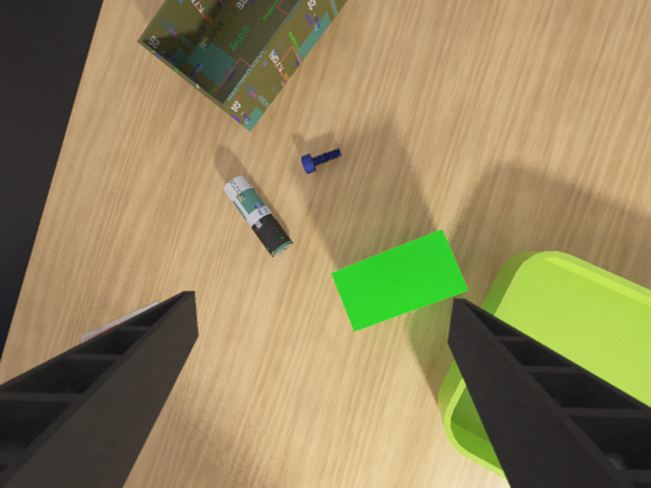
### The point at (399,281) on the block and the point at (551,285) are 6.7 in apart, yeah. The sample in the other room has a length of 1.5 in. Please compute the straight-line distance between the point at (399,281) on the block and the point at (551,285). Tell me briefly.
It comes to 6.7 in.

